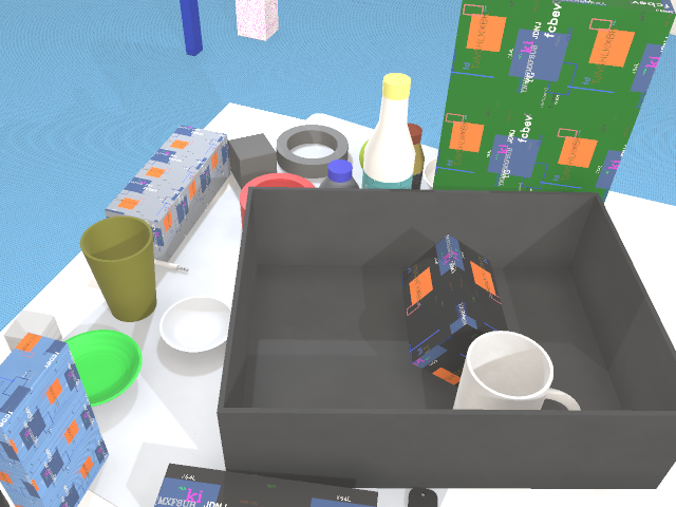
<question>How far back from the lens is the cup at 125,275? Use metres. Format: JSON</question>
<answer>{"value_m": 0.701}</answer>
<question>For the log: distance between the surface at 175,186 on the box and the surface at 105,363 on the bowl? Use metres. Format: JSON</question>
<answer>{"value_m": 0.241}</answer>
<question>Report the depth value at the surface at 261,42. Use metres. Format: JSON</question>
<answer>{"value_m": 3.135}</answer>
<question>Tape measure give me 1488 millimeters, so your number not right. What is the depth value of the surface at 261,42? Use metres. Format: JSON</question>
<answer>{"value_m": 1.488}</answer>
